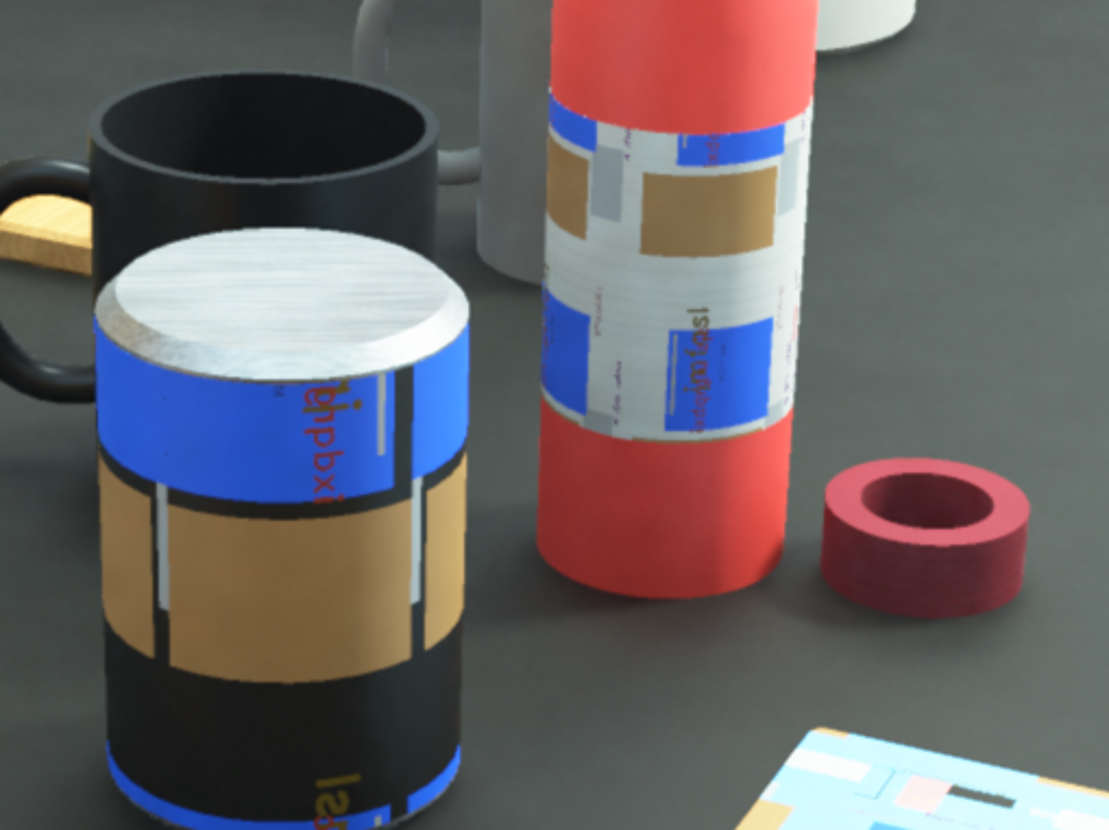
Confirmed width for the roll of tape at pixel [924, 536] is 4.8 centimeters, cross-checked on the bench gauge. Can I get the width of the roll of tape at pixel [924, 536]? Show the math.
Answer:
Real span ~ 4.8 cm (as stated)
There's nothing to calculate: the width is 4.8 cm.
